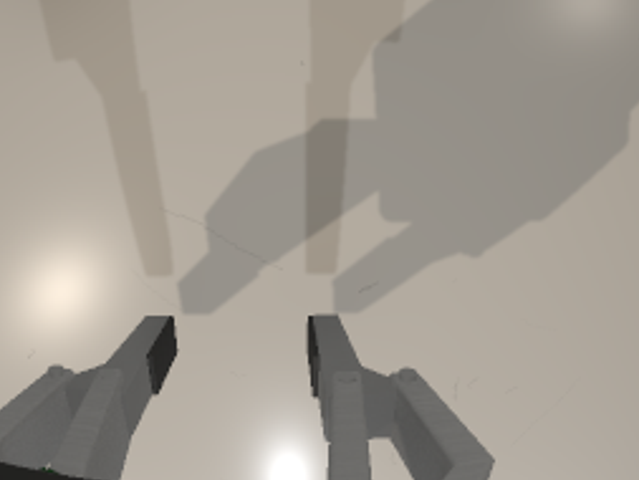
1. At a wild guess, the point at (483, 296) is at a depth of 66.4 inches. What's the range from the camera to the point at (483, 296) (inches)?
6.5
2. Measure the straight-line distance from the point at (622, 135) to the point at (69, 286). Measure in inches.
9.1
